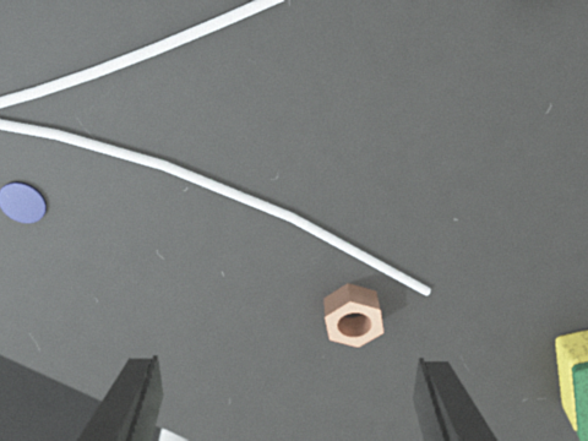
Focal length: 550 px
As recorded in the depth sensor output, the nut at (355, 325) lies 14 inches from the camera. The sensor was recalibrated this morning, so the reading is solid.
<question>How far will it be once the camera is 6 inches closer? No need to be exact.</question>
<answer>It works out to 8 inches.</answer>
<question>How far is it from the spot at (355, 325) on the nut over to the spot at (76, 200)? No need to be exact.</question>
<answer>I get 7 inches.</answer>
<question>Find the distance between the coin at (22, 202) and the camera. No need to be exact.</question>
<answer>That's 12 inches.</answer>
